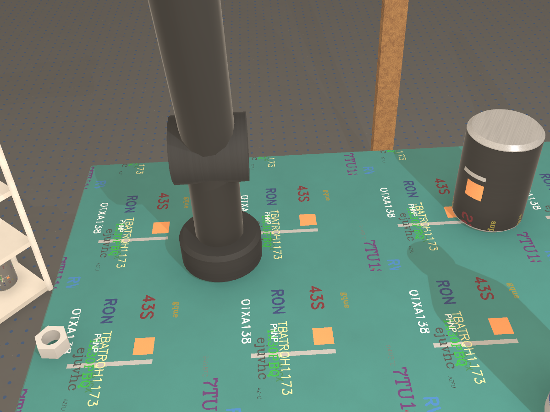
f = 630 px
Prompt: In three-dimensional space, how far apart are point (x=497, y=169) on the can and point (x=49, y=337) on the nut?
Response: Approximately 447 mm

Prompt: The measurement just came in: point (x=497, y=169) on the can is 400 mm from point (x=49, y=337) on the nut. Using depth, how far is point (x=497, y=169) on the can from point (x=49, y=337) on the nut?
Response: 400 mm

